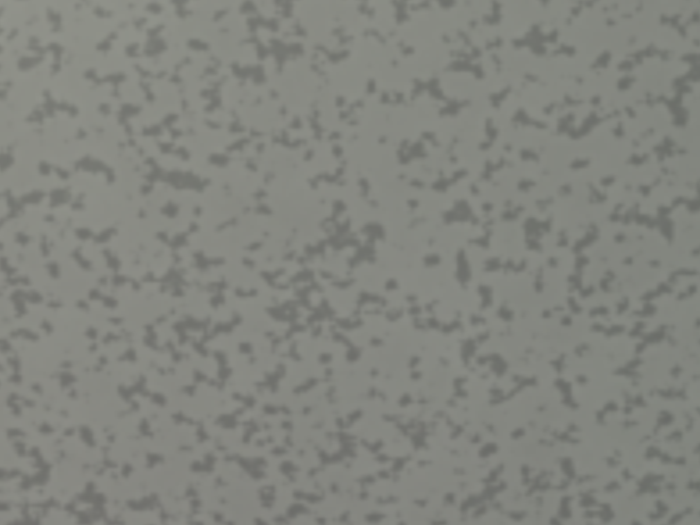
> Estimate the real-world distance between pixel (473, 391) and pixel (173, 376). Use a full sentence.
From pixel (473, 391) to pixel (173, 376) it is 0.172 metres.
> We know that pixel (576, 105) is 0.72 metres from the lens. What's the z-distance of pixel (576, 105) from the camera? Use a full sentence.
The distance between the lens and pixel (576, 105) is 0.72 metres.
